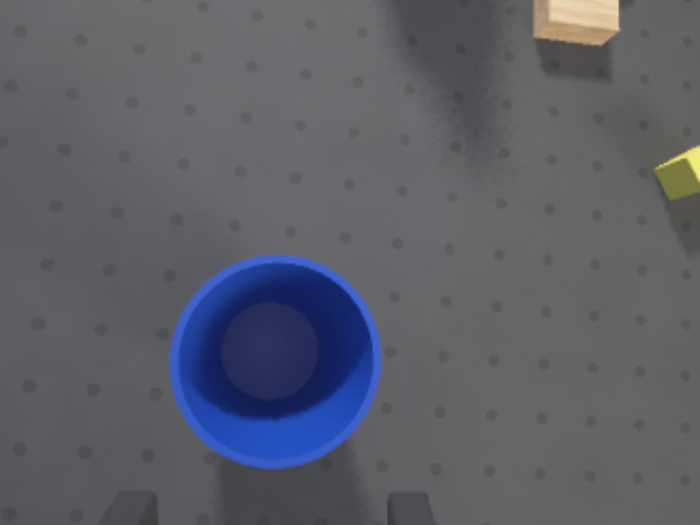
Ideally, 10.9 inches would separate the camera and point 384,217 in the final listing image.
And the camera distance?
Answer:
About 12.3 inches.
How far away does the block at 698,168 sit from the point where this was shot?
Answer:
The block at 698,168 sits about 12.6 inches away.
